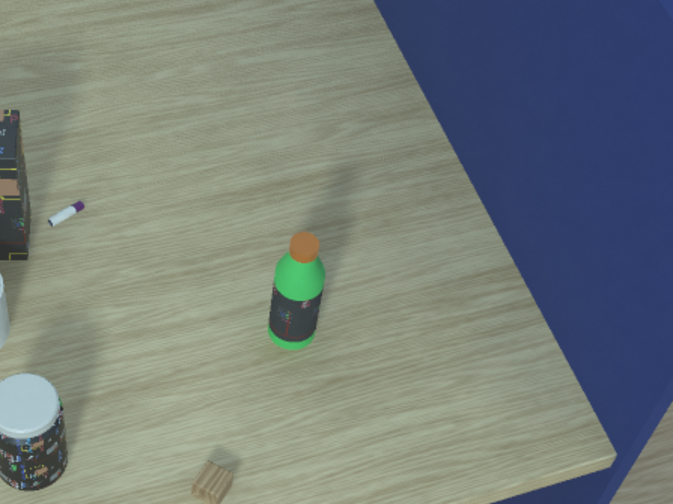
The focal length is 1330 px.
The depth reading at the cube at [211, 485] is 1.31m.
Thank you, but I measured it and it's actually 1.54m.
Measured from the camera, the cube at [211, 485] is 1.54m away.
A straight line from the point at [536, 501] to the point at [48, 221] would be 0.81m long.
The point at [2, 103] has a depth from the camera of 1.91m.
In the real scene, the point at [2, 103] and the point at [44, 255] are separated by 0.28m, point to point.
